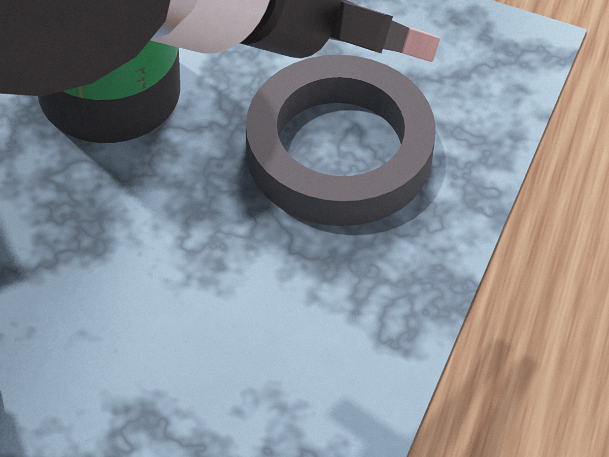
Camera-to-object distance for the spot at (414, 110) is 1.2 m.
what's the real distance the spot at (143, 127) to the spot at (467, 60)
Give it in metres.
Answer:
around 0.235 m
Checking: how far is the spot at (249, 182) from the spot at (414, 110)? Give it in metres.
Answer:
around 0.12 m
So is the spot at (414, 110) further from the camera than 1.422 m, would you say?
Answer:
nope
